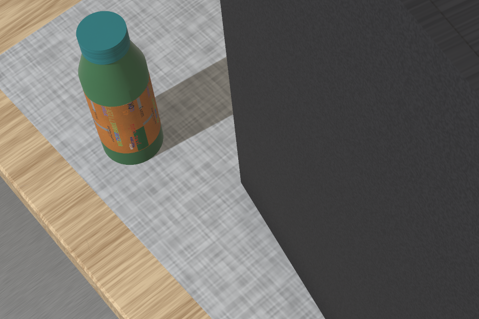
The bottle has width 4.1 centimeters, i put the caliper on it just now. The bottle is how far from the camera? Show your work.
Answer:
True span = 4.1 cm (your figure)
Opposite edges: (86, 98), (149, 77)
Apparent span = sqrt((149 - 86)^2 + (98 - 77)^2) = 66 px
Focal length ≈ 910 px
Depth = focal length * true span / apparent span = 910 * 4.1 / 66 = 56.5 cm
